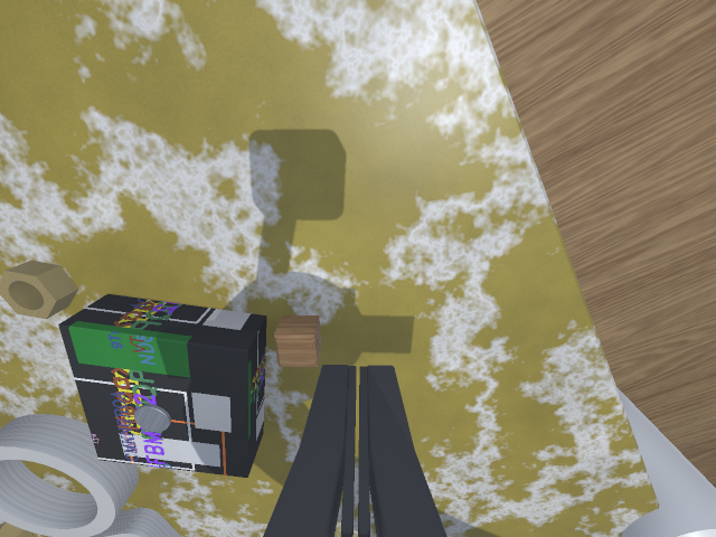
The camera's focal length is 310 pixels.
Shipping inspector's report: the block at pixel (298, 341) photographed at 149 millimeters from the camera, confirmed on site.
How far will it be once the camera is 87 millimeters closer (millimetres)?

Going by the figure you gave, it's 62 millimeters.

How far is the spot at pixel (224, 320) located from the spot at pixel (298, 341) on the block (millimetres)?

I get 41 millimeters.

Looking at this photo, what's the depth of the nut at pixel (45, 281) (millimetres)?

149 millimeters.

